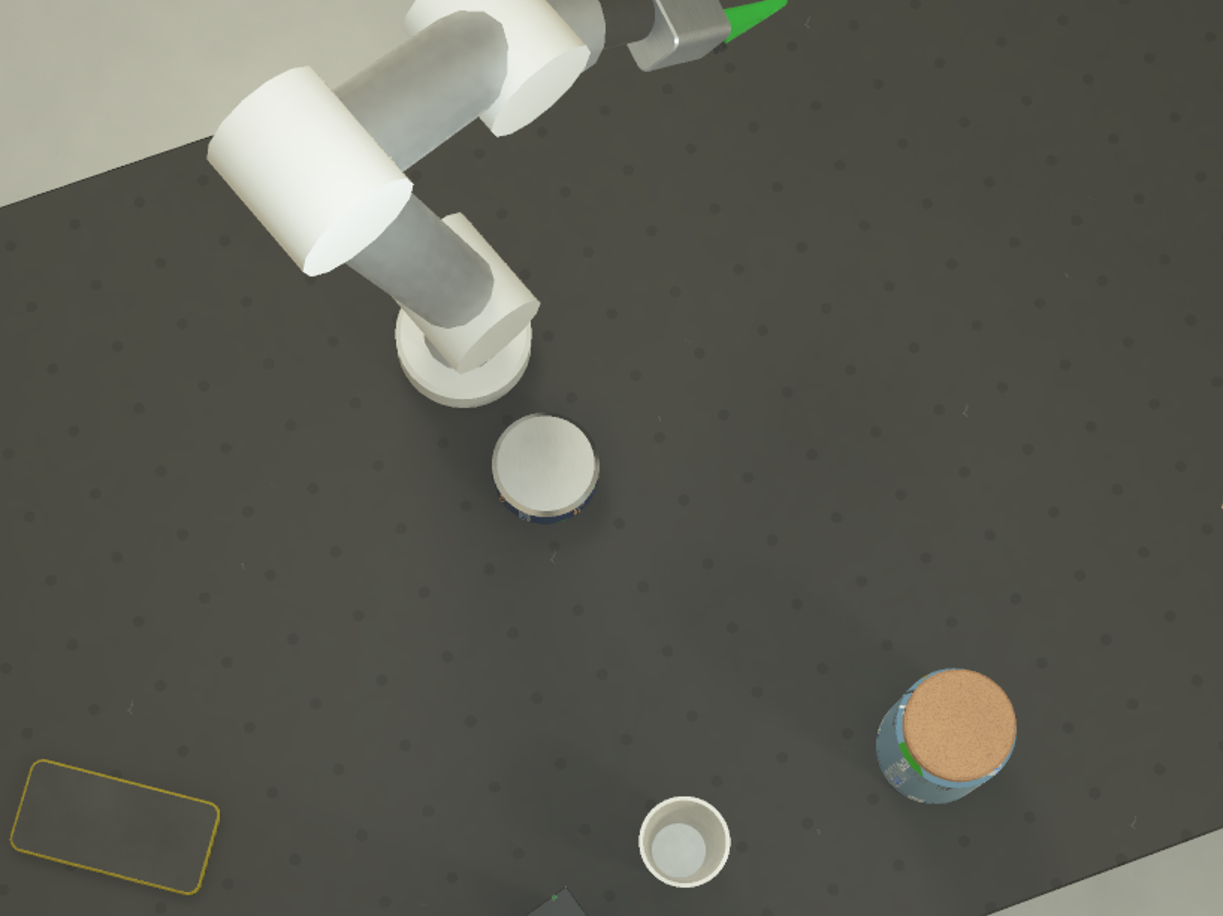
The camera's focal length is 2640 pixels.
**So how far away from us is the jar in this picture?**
around 194 cm

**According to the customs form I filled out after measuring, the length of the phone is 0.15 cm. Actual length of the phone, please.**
About 15 cm, going by the photo. Is 0.15 cm a typo?

